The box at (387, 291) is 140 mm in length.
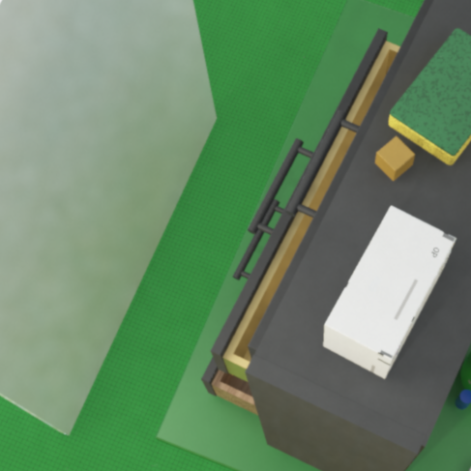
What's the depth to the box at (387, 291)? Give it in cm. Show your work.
Physical size = 14.0 cm (your figure)
Endpoints: (350, 360), (423, 221)
Size in the image = sqrt((423 - 350)**2 + (360 - 221)**2) = 157 px
Focal length ~ 1000 px
Depth = focal length * physical size / size in the image = 1000 * 14.0 / 157 = 89.2 cm
